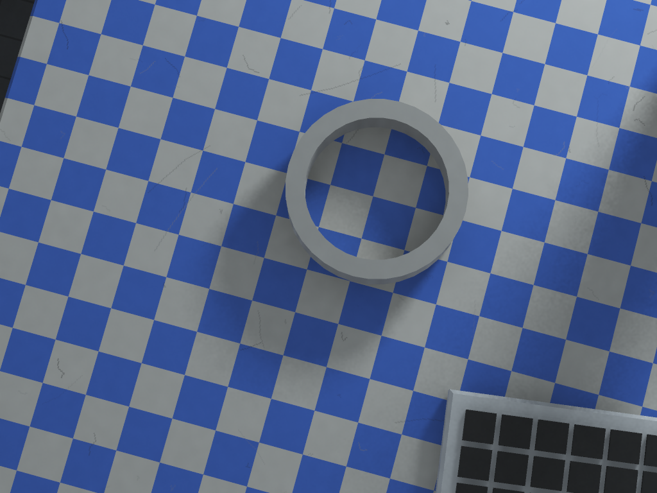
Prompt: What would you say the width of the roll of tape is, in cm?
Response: 9.6 centimetres or so.

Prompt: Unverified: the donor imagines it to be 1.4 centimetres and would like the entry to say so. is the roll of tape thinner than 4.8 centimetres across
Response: no

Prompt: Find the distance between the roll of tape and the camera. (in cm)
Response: The depth is 84.9 centimetres.

